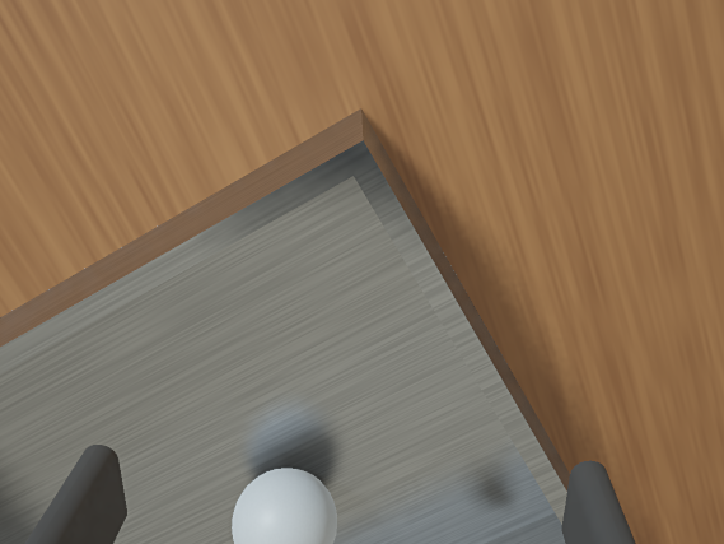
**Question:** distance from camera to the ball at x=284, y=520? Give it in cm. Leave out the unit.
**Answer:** 24.7

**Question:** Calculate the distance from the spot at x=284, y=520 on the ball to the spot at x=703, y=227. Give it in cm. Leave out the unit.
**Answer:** 18.2

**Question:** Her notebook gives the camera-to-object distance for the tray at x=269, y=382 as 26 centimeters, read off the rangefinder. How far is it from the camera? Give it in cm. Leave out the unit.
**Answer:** 26

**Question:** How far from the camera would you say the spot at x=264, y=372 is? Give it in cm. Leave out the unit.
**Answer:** 25.8

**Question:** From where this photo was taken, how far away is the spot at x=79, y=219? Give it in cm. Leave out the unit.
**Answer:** 23.7

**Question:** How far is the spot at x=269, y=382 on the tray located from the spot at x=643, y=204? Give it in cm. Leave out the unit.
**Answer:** 14.9

